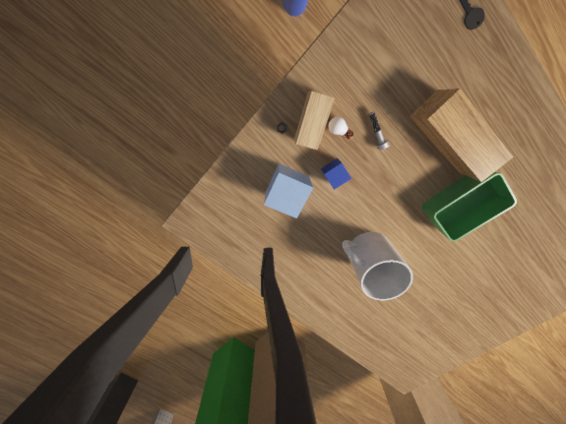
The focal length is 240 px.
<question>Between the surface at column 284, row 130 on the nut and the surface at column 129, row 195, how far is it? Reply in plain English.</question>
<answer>They're about 45.5 in apart.</answer>
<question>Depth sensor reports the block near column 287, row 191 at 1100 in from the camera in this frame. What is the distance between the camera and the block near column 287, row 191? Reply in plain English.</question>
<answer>1100 in can't be right. It looks like about 14.8 in.</answer>
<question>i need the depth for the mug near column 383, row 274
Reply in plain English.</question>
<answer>The mug near column 383, row 274 sits about 18.9 in away.</answer>
